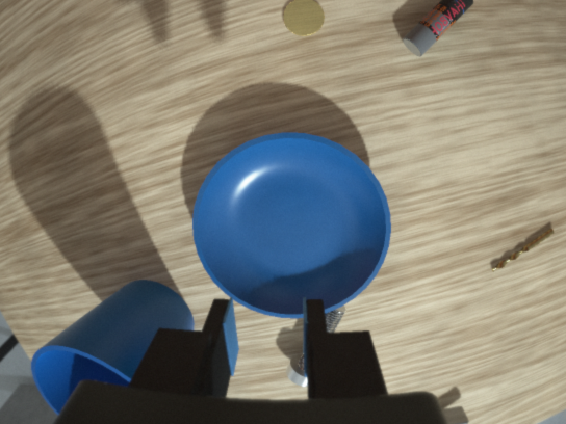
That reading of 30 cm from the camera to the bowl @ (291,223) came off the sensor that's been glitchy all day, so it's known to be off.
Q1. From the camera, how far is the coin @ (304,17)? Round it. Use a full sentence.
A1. The distance between the lens and the coin @ (304,17) is 16 cm.

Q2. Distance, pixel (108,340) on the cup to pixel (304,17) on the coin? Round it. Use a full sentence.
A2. A string stretched from pixel (108,340) on the cup to pixel (304,17) on the coin would measure 20 cm.

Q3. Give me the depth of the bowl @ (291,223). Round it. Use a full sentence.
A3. The bowl @ (291,223) has a depth from the camera of 20 cm.

